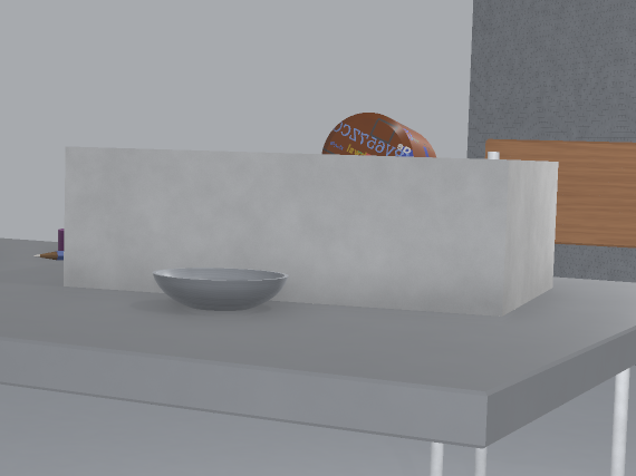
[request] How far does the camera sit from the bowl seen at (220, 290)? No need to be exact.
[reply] Roughly 38 in from the viewpoint.
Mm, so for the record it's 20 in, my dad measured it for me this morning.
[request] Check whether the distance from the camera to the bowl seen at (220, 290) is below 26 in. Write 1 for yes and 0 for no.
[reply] 1
